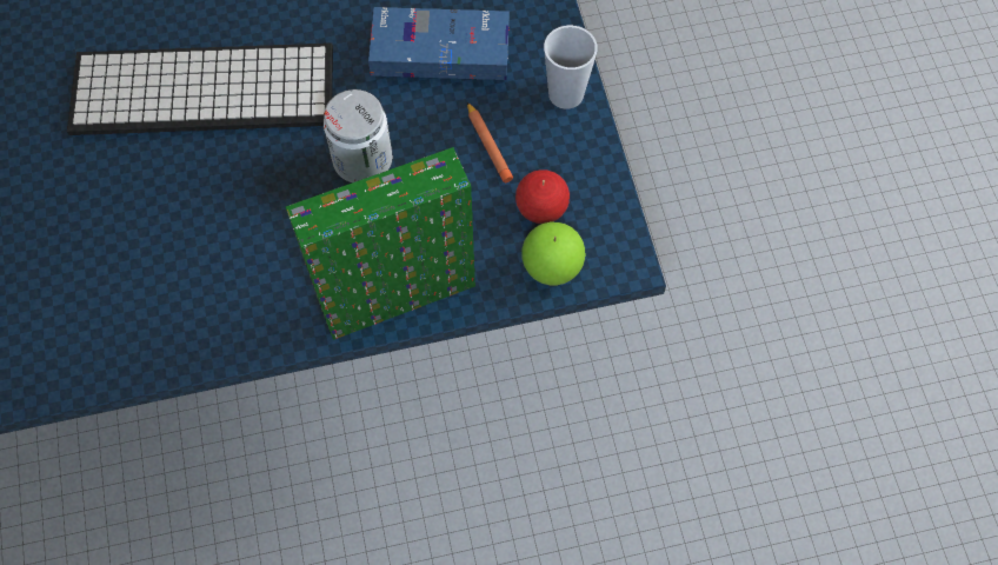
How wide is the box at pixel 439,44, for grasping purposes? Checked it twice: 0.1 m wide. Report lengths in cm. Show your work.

Real size ≈ 10.0 cm (from the question)
No estimate is needed, so the answer is 10.0 cm.
